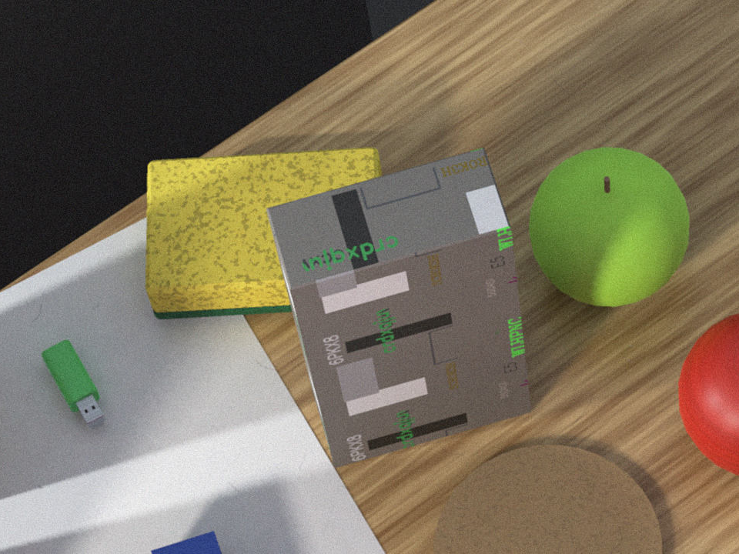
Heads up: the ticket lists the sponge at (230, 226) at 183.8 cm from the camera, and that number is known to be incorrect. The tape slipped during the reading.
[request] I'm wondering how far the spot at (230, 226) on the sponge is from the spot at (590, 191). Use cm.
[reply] approximately 16.4 cm
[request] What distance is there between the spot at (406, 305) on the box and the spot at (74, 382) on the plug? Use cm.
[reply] approximately 19.7 cm
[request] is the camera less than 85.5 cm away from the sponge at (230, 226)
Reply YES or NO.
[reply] NO
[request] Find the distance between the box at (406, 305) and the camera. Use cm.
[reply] approximately 120.7 cm
